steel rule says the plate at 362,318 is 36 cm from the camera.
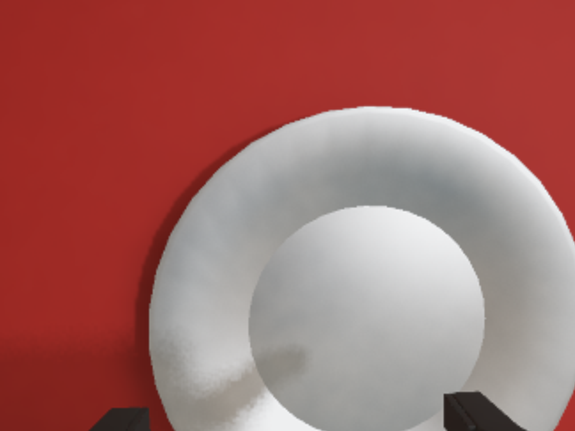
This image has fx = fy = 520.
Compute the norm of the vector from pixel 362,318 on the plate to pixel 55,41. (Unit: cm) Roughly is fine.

about 27 cm

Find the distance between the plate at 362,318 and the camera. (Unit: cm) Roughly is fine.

36 cm

